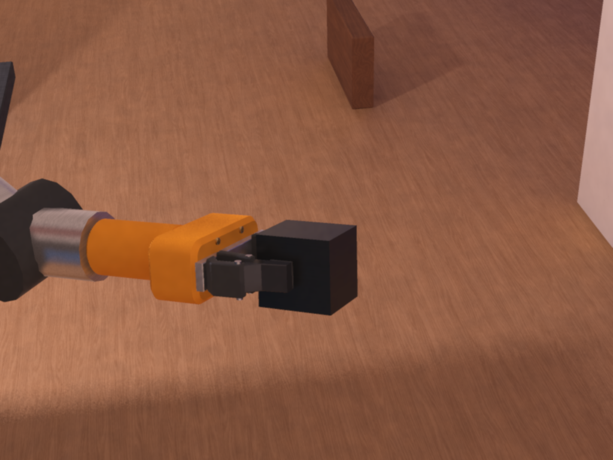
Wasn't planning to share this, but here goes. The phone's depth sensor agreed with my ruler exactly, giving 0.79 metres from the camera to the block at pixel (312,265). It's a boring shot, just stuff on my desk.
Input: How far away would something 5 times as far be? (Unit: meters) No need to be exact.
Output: 3.95 metres
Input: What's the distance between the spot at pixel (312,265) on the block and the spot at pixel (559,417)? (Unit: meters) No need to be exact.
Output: 1.67 metres
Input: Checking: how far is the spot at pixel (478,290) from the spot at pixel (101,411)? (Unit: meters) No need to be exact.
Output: 1.03 metres
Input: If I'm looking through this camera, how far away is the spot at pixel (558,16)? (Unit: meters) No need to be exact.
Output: 4.51 metres
